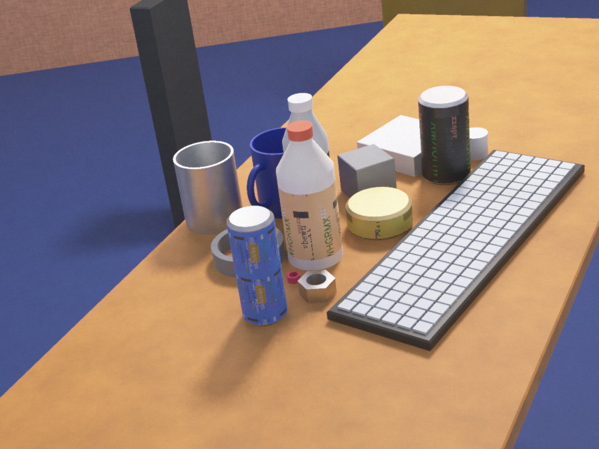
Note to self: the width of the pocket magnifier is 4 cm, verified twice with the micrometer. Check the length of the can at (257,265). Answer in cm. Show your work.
Distance ≈ 110.3 cm
Opposite edges: (248, 206), (267, 325)
Apparent size = sqrt((267 - 248)^2 + (325 - 206)^2) = 121 px
Focal length ≈ 980 px
Real size = distance * apparent size / focal length = 110.3 * 121 / 980 = 13.6 cm
